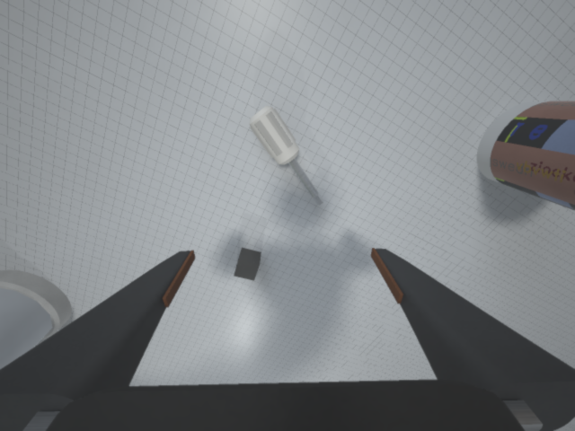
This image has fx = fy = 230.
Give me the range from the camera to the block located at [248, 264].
231 mm
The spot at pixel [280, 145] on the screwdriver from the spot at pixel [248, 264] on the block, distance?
119 mm
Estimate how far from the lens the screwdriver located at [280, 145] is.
181 mm
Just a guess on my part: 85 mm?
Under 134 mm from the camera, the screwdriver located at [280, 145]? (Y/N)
N
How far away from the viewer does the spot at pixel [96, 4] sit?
159 mm
